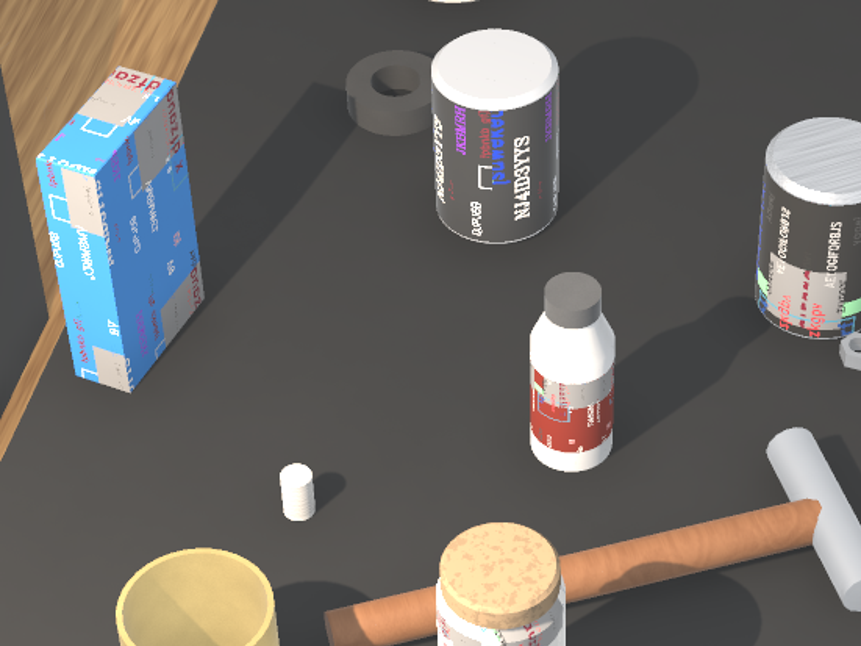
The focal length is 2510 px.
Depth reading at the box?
1.35 meters
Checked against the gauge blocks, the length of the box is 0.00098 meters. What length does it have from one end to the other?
0.00098 meters can't be right. It looks like about 0.17 meters.
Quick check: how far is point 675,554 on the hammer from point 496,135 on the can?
0.29 meters
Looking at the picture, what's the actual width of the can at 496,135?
0.07 meters
